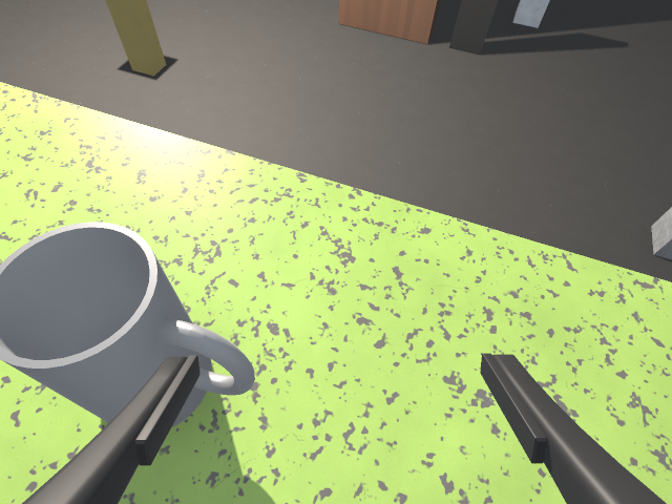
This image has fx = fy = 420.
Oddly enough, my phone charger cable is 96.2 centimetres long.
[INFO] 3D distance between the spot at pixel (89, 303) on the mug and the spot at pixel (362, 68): 188.5 centimetres
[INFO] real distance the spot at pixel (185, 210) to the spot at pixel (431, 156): 137.1 centimetres
